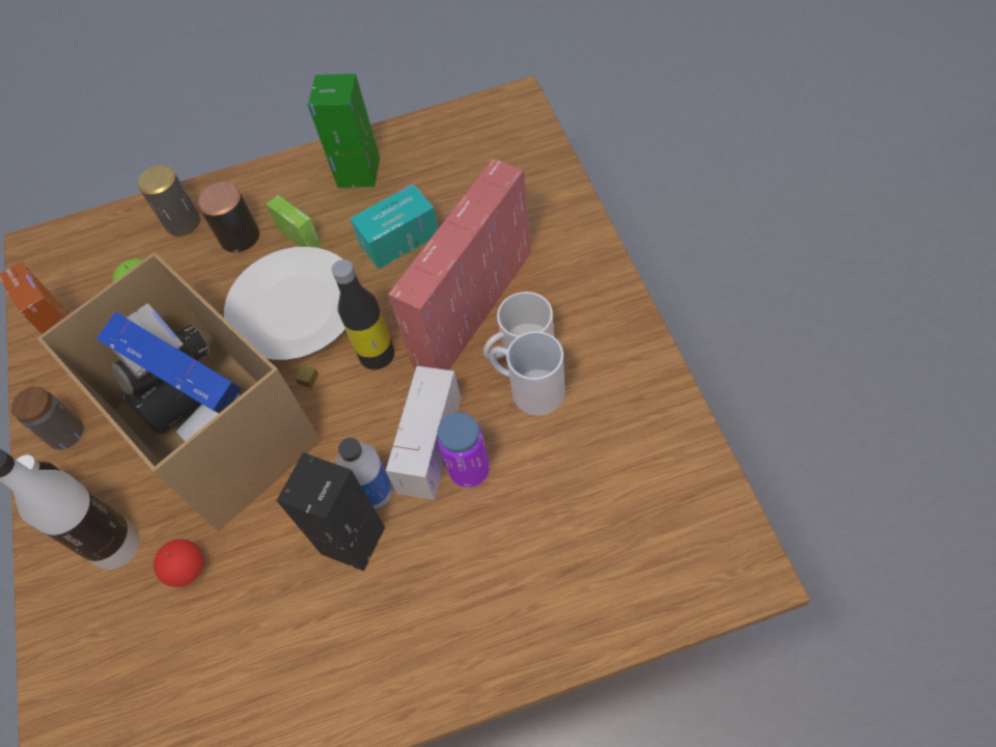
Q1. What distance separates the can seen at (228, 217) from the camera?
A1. 1453 millimeters, roughly.

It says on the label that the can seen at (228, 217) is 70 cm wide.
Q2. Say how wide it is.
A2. That 70 cm doesn't fit this picture. I'd estimate 70 millimeters.

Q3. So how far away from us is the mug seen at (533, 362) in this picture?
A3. It's 1333 millimeters away.

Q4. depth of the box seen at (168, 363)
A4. 1166 millimeters from the camera.

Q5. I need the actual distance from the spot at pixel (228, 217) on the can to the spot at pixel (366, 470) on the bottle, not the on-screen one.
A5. About 561 millimeters apart.

